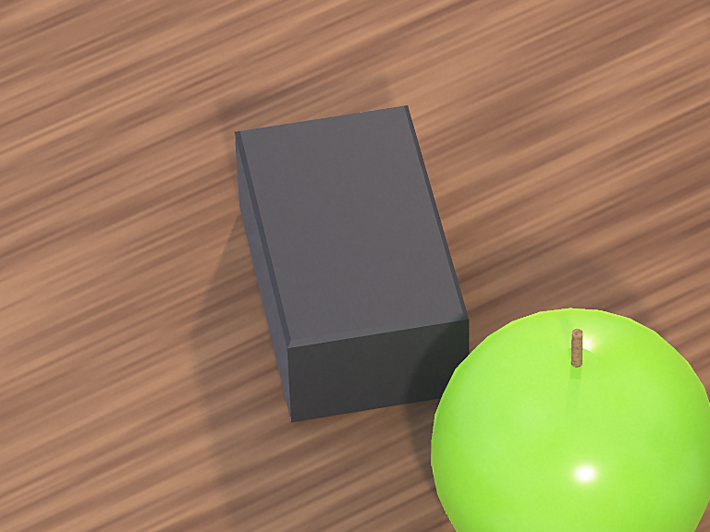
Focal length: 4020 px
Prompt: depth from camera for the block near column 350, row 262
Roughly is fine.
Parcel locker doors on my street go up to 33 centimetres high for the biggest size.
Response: The depth is 96 centimetres.

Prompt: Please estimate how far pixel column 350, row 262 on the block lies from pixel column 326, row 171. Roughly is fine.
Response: 3 centimetres or so.

